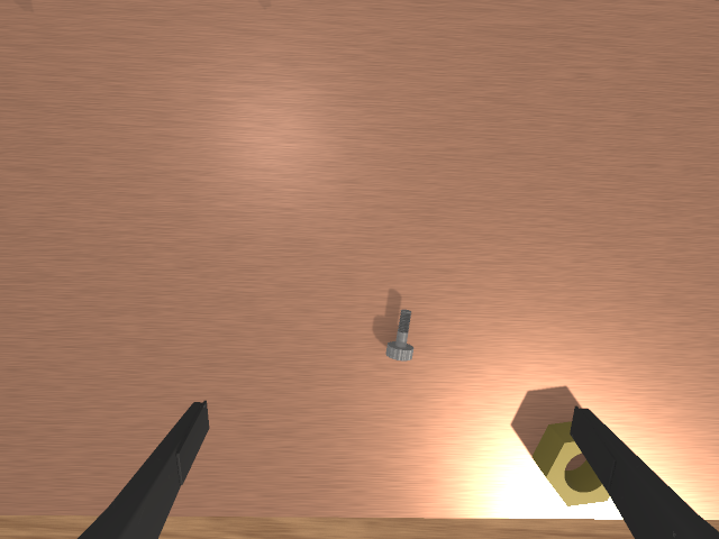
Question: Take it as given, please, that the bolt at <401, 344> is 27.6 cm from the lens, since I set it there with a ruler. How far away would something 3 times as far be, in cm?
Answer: 82.8

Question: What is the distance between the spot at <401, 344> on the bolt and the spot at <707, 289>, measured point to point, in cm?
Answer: 18.9

